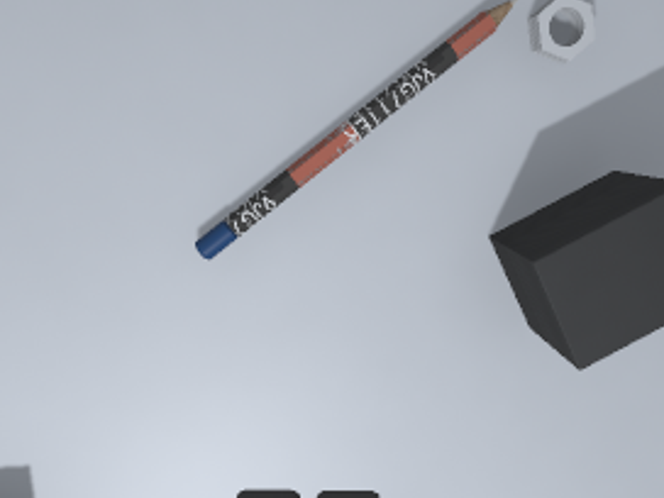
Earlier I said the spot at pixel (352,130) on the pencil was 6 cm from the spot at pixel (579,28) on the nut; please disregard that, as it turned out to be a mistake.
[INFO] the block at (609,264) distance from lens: 20 cm.
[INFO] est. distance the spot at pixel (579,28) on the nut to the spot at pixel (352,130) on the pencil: 9 cm.
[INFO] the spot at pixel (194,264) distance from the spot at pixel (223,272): 1 cm.
